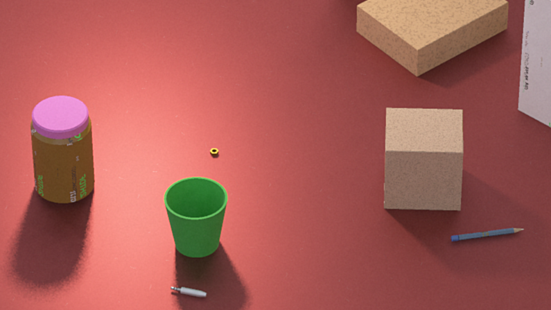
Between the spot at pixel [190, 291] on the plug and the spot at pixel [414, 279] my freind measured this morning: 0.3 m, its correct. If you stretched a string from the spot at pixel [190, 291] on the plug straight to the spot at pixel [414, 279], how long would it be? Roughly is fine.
0.3 m
